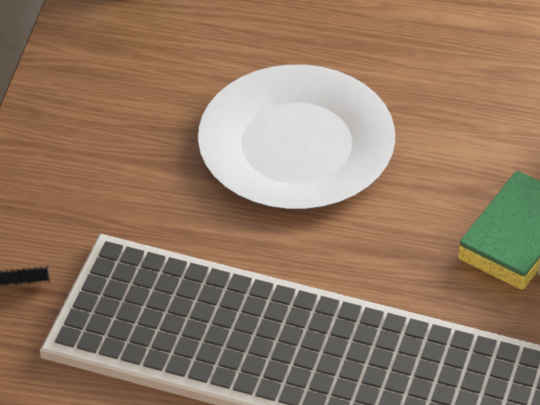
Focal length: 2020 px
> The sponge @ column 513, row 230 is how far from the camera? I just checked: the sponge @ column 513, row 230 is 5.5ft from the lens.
Using the given value, 5.5ft.
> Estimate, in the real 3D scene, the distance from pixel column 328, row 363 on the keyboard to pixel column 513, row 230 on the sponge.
0.7ft
